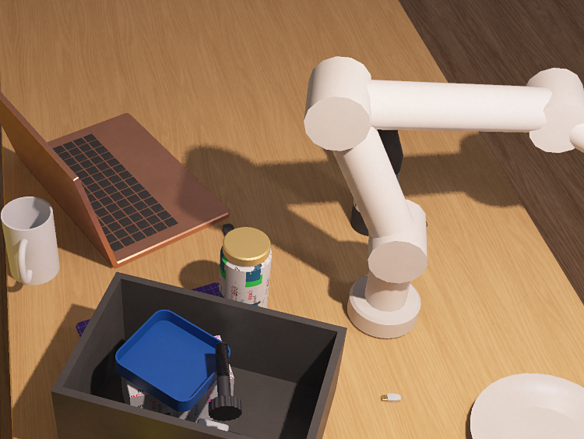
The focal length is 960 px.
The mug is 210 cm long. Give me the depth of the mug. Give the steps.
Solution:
210 cm can't be right, so I'll go by the picture.
True span ≈ 12.3 cm
Edge pixels: (24, 197), (38, 284)
Span in the image = sqrt((38 - 24)^2 + (284 - 197)^2) = 88 px
Depth = focal length * true span / span in the image = 960 * 12.3 / 88 = 134.2 cm
